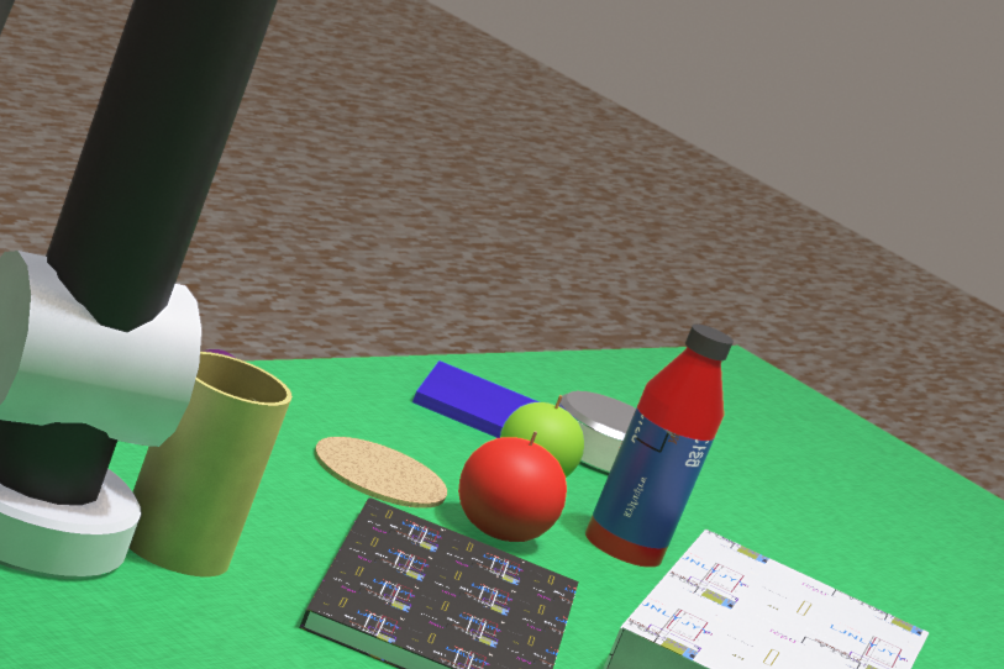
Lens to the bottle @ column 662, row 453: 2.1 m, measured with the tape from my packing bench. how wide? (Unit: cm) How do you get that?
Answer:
Distance = 210.0 cm, as given
Opposite edges: (629, 428), (704, 459)
Size in the image = √((704 - 629)² + (459 - 428)²) = 81 px
Focal length ≈ 2870 px
True size = distance · size in the image / focal length = 210.0 · 81 / 2870 = 5.9 cm
